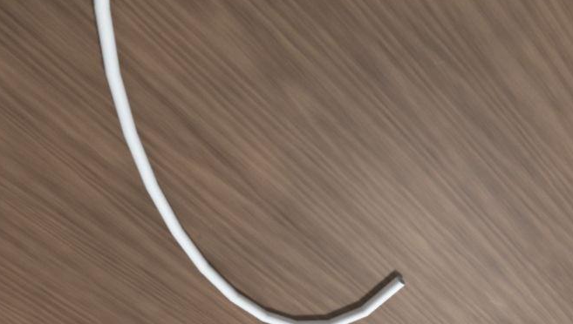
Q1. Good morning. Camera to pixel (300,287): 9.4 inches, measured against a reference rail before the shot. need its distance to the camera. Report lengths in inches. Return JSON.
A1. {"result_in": 9.4}

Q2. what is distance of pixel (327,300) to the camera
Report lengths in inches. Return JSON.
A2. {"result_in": 9.5}

